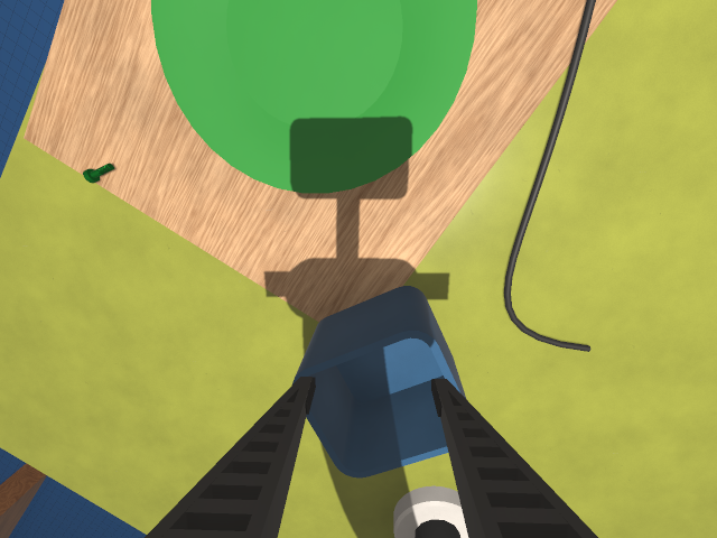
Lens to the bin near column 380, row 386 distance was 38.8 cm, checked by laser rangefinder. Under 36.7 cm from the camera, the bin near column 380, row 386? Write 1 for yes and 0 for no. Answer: 0
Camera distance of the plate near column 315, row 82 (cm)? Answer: 30.2 cm.
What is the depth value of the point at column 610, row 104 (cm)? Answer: 29.3 cm.
